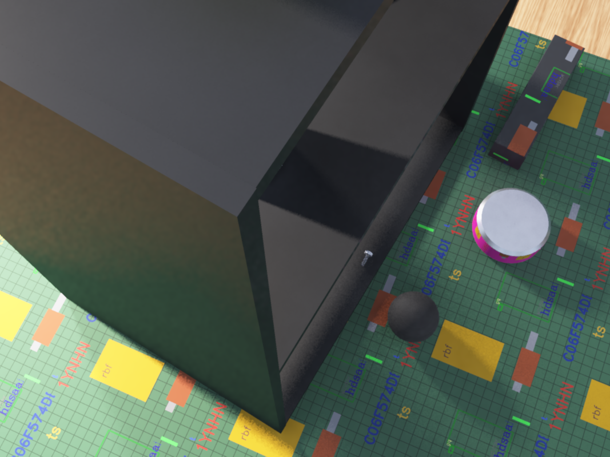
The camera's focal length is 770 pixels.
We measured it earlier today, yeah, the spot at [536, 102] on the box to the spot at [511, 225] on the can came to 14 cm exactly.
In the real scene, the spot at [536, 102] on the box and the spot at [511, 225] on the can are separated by 14 cm, point to point.
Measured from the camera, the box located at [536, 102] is 79 cm away.
